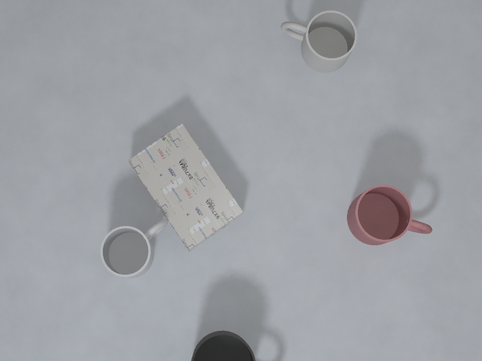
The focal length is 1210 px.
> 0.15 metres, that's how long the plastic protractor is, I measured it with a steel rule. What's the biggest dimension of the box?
About 0.15 metres.
